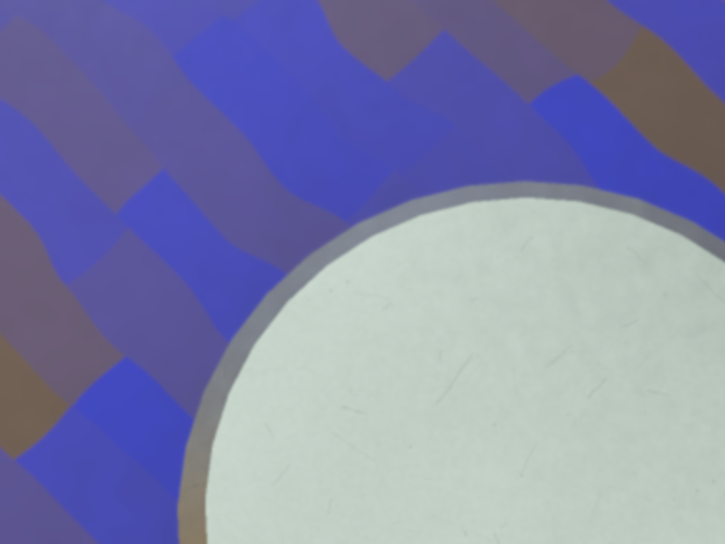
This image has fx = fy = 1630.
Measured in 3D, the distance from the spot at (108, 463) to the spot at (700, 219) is 9.3 centimeters.
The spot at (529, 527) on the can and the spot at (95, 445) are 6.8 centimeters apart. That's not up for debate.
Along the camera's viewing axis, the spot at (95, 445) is 21.9 centimeters out.
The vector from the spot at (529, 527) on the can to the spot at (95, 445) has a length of 6.8 centimeters.
